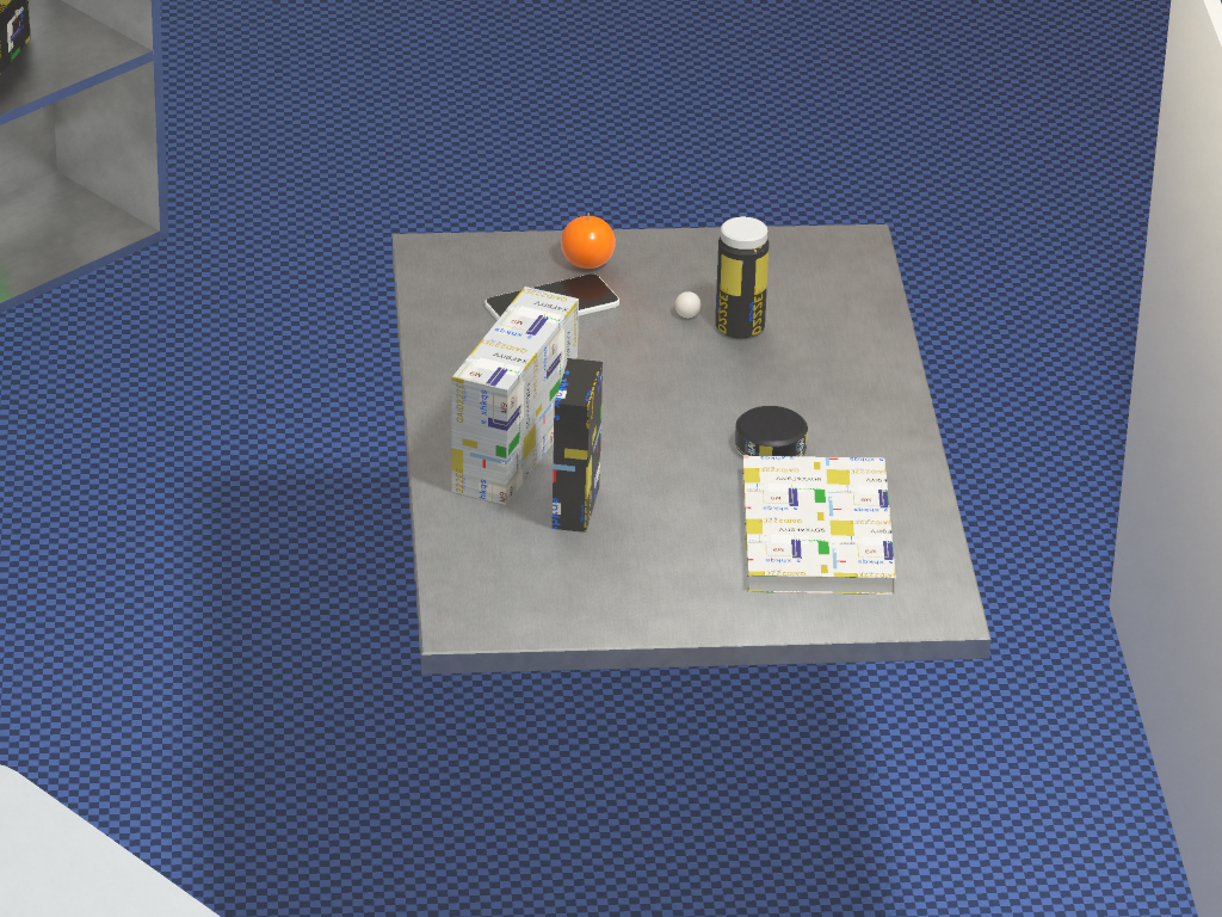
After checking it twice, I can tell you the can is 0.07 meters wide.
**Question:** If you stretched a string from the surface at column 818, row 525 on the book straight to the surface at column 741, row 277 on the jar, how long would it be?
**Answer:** approx. 0.37 meters

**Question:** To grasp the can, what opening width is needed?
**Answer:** 0.07 meters

